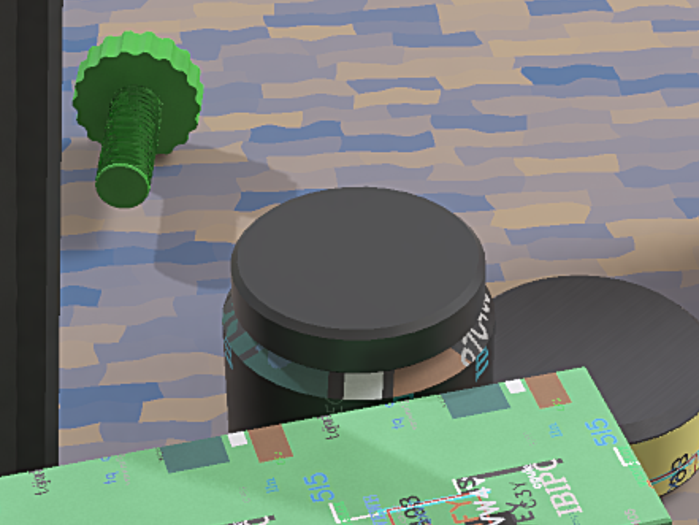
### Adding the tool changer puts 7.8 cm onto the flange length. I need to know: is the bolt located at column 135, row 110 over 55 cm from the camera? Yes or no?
Yes

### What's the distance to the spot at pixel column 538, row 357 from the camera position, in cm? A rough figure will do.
73

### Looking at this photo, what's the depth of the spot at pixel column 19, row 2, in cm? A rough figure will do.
61

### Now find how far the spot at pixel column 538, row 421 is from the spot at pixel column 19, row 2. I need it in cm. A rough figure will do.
17

